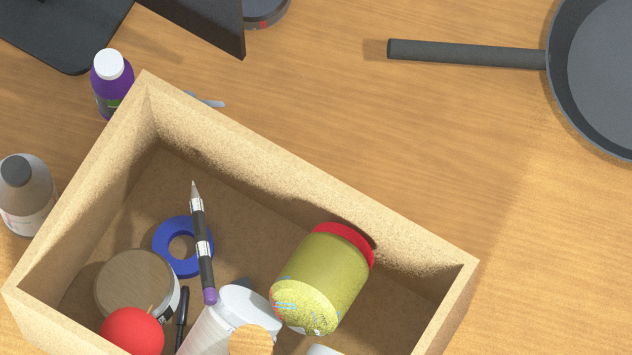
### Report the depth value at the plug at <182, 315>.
2.67 meters.

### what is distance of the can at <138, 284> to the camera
2.63 meters.

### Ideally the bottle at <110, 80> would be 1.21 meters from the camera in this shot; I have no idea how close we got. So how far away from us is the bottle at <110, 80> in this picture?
2.63 meters.

